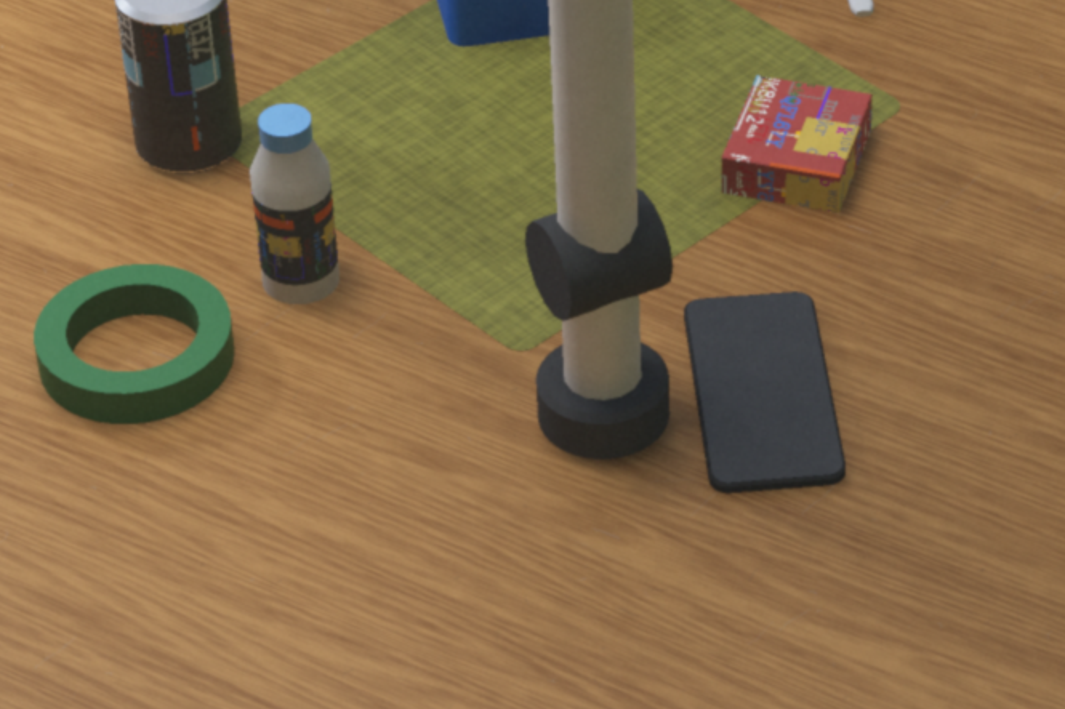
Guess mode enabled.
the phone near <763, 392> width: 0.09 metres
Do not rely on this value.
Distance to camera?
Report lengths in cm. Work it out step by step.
Physical size ≈ 7.6 cm
Edge pixels: (698, 402), (827, 382)
Apparent size = √((827 − 698)² + (402 − 382)²) = 131 px
Focal length ≈ 3570 px
Depth = focal length × physical size ÷ apparent size = 3570 × 7.6 ÷ 131 = 207.1 cm
